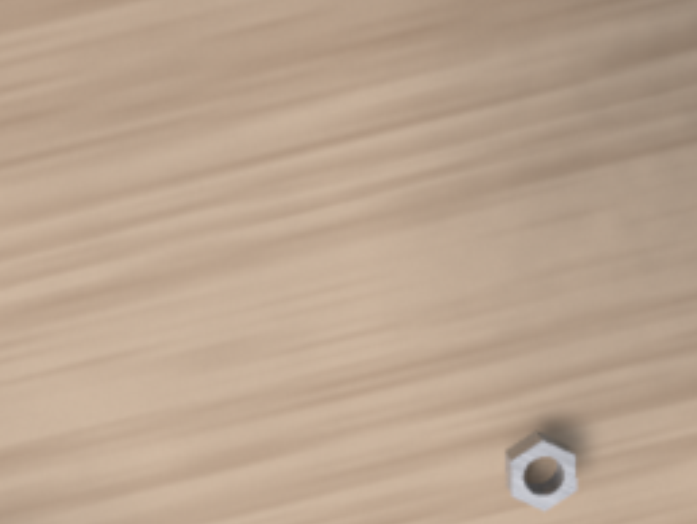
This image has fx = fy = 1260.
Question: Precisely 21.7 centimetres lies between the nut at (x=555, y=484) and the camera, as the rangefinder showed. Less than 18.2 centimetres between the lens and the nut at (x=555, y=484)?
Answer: No.

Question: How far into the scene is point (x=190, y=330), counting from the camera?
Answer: The camera is 21.2 centimetres from point (x=190, y=330).

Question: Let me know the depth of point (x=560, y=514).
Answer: 22.2 centimetres from the camera.

